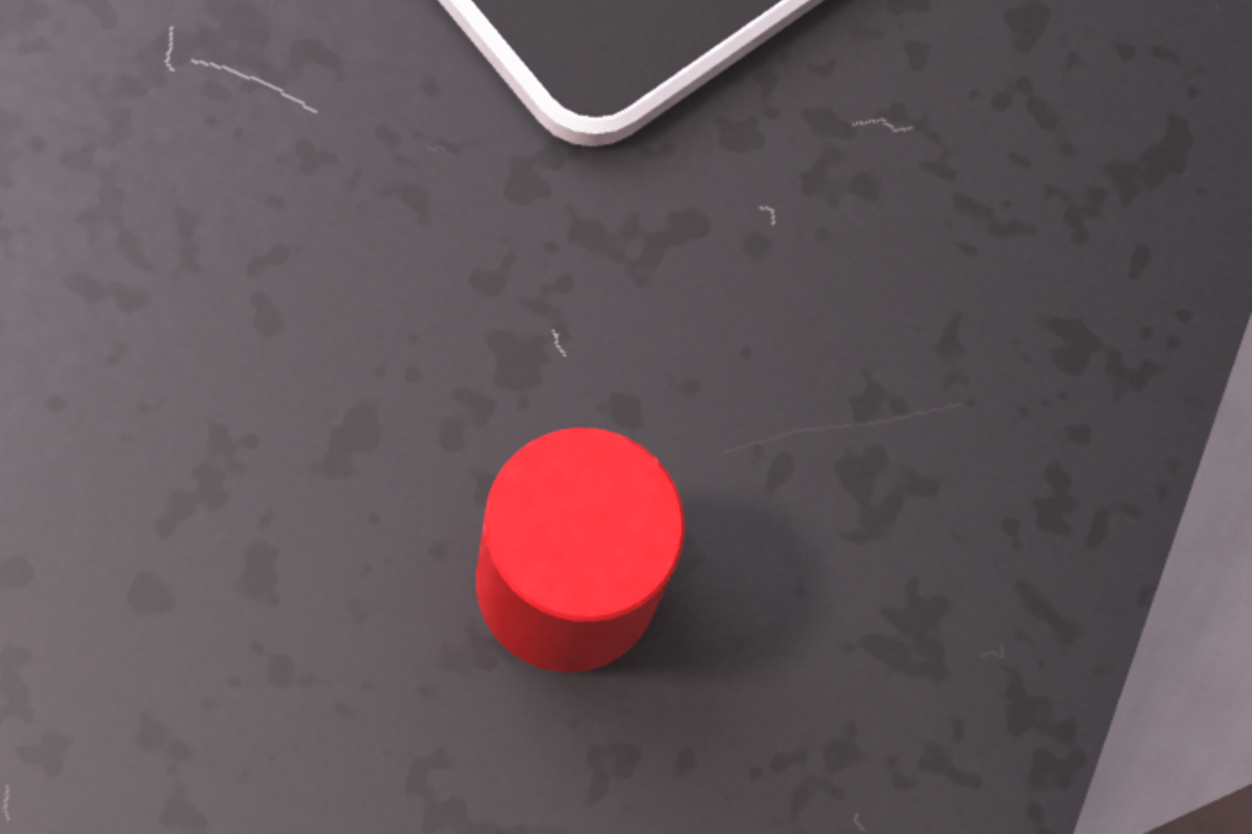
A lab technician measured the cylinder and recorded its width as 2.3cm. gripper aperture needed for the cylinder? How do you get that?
Actual span = 2.3 cm (your figure)
Answer: 2.3 cm
